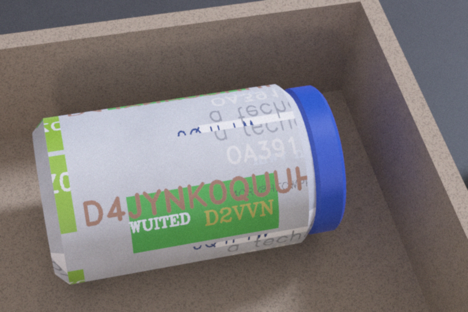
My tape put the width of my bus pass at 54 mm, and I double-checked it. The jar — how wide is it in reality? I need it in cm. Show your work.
Depth ~ 44.4 cm
Edge pixels: (179, 98), (205, 259)
Size in the image = sqrt((205 - 179)**2 + (259 - 98)**2) = 163 px
Focal length ~ 930 px
True size = depth * size in the image / focal length = 44.4 * 163 / 930 = 7.8 cm
